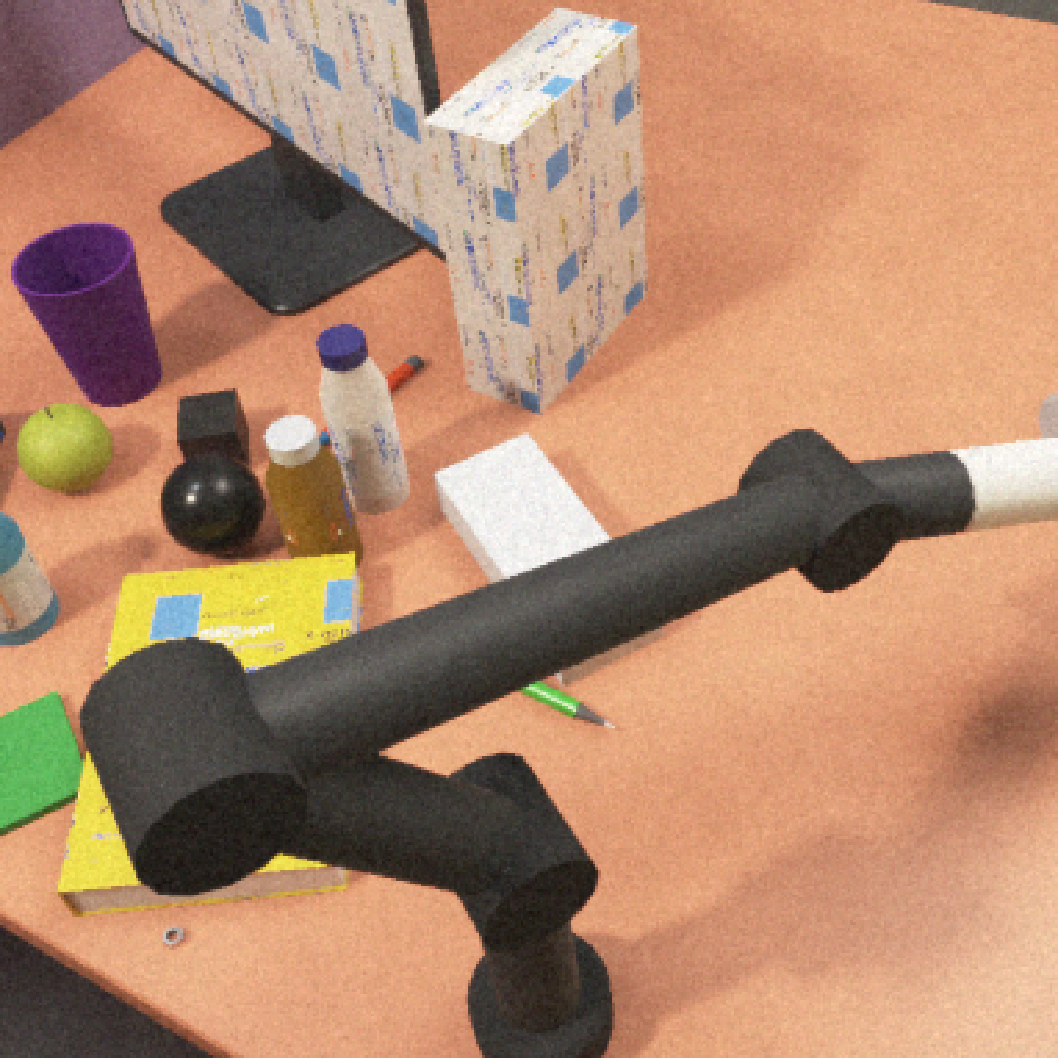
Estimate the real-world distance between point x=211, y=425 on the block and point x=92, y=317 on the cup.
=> 11.4cm.
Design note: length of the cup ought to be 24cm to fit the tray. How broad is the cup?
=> 7.6cm.
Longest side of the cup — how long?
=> 13.1cm.
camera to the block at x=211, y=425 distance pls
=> 92.4cm.
